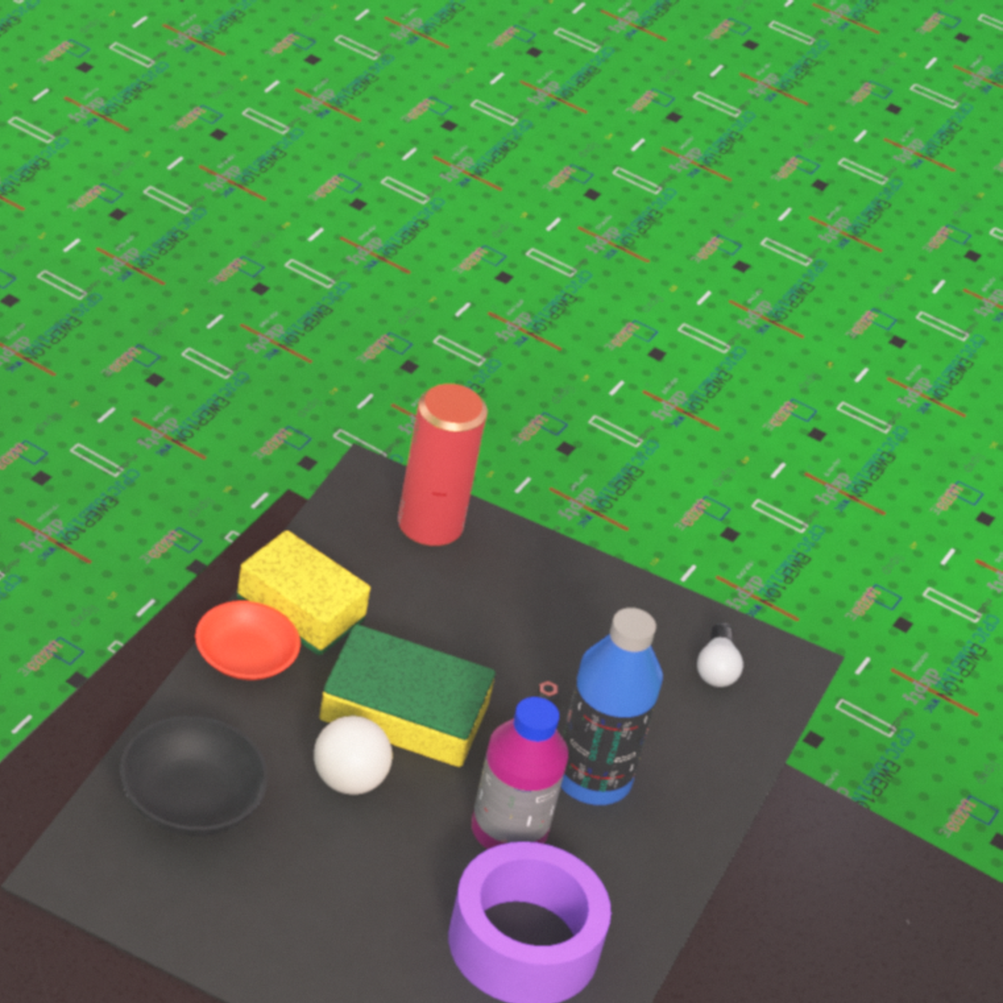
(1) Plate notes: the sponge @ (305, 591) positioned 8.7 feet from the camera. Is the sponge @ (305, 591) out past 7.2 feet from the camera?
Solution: Yes.
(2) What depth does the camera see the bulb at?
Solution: 8.7 feet.
